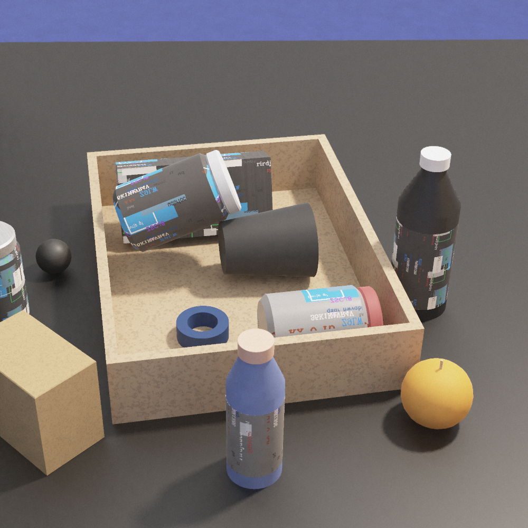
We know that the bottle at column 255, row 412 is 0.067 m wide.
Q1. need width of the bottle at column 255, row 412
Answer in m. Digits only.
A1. 0.067

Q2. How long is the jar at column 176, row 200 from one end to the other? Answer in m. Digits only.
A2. 0.173

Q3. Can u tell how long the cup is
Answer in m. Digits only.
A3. 0.153

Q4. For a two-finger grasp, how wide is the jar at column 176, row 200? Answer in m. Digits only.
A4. 0.104

